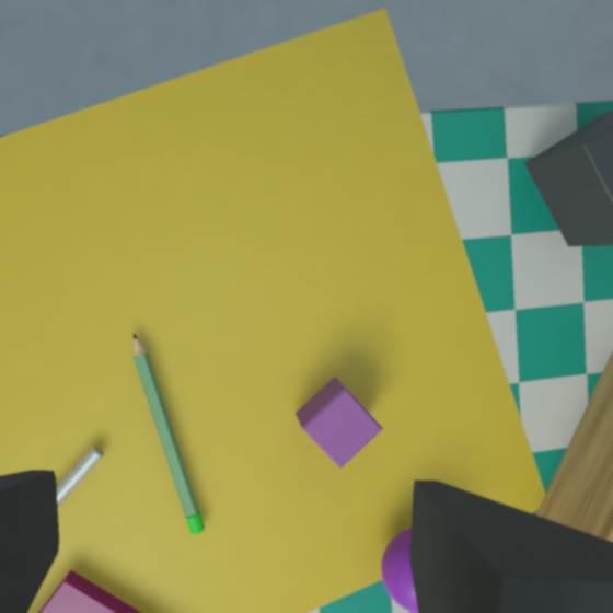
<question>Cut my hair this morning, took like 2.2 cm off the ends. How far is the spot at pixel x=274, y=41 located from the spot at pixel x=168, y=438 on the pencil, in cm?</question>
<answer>Roughly 90.4 cm</answer>
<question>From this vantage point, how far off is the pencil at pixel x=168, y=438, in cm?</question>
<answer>Roughly 30 cm</answer>
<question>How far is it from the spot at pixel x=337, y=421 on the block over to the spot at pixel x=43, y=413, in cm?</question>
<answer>Roughly 15.2 cm</answer>
